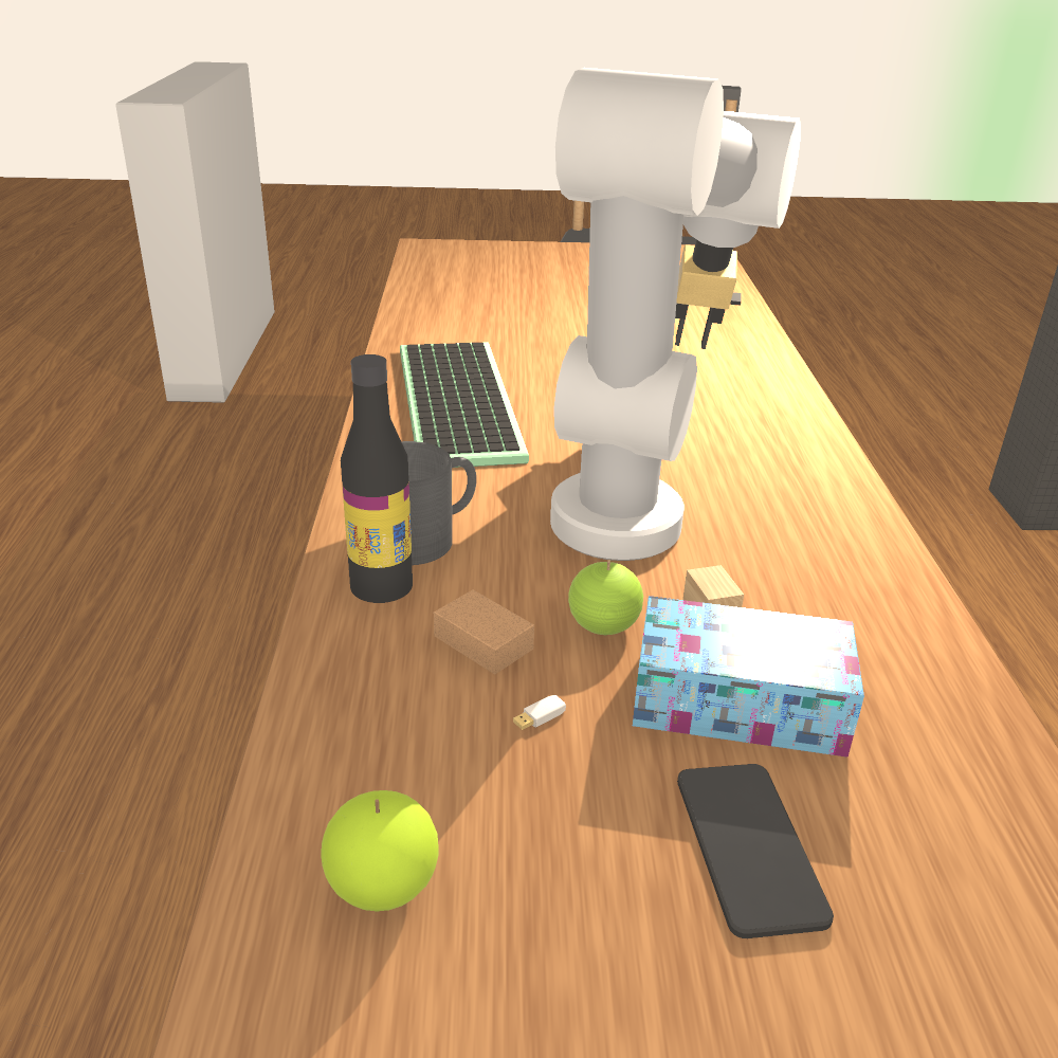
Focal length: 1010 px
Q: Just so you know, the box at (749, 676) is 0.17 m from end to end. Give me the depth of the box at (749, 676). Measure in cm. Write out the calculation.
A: True span = 17.0 cm (your figure)
Endpoints: (640, 660), (862, 691)
Apparent span = √((862 − 640)² + (691 − 660)²) = 224 px
Depth = focal length × true span / apparent span = 1010 × 17.0 / 224 = 76.7 cm
